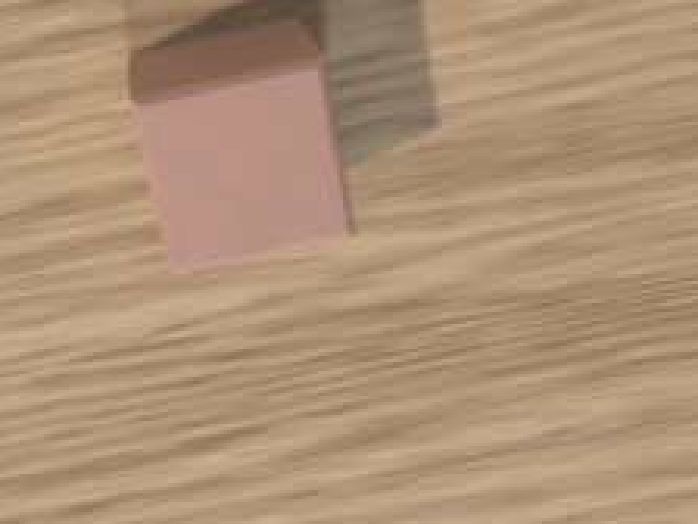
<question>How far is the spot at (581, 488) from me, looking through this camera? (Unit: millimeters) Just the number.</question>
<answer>262</answer>
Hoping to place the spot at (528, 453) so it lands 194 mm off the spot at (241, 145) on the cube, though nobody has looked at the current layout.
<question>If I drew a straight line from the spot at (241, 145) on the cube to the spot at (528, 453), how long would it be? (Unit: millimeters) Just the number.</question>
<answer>100</answer>
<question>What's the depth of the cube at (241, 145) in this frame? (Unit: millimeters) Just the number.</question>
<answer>190</answer>
